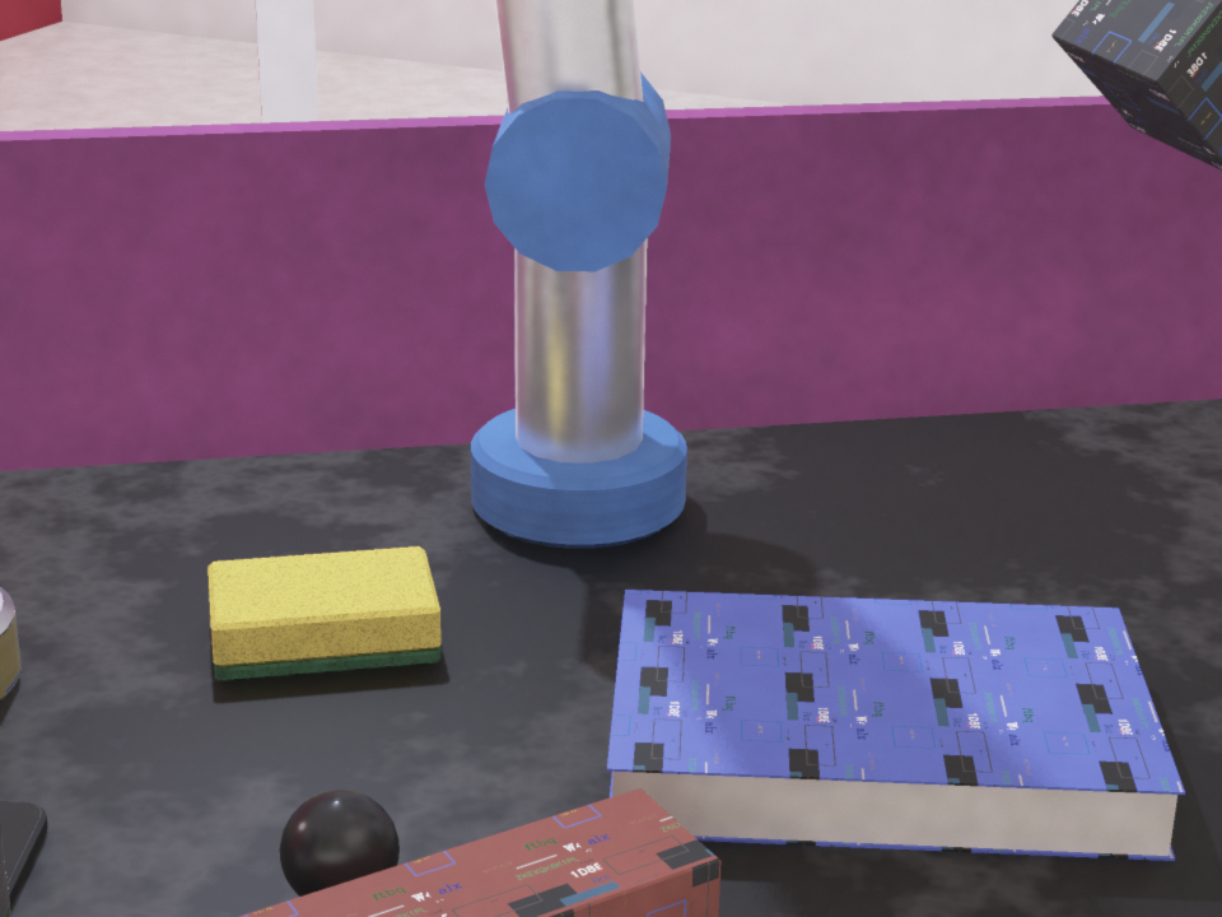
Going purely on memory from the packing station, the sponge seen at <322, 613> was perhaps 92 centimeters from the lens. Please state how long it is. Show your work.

Depth ≈ 84.1 cm
Edges: (211, 621), (439, 604)
Span in the image = √((439 - 211)² + (621 - 604)²) = 229 px
Focal length ≈ 2090 px
Physical span = depth × span in the image / focal length = 84.1 × 229 / 2090 = 9.2 cm
